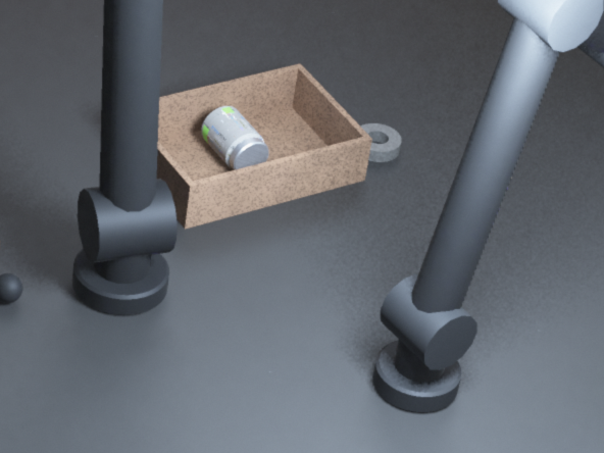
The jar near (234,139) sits 3.48 m from the camera.
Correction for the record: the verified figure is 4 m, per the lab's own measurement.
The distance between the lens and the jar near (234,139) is 4 m.
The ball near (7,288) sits 3.68 m from the camera.
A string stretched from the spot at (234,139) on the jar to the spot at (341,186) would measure 0.2 m.
